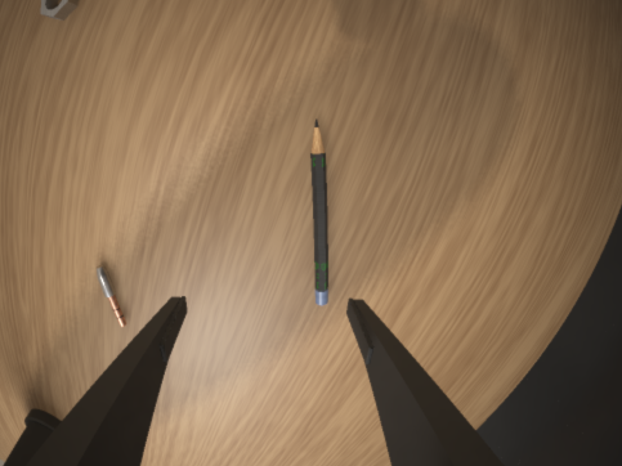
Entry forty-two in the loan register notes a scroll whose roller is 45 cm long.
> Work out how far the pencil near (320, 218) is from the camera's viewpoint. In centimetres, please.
19.6 cm
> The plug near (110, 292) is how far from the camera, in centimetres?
19.8 cm
